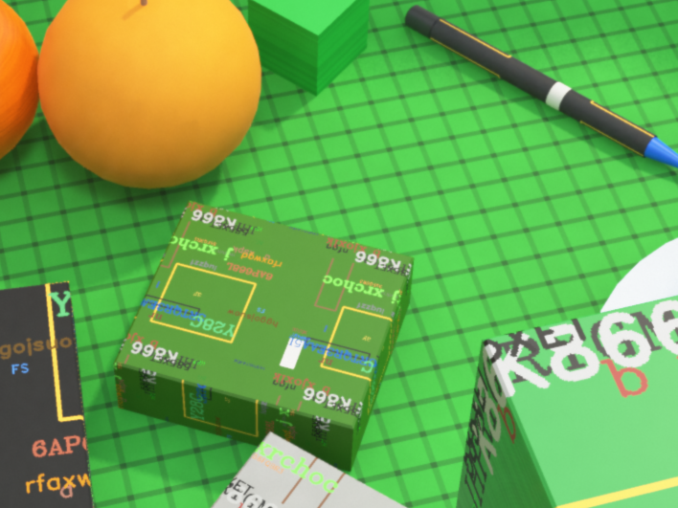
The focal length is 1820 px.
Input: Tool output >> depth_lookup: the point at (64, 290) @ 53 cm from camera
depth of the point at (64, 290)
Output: 53 cm.
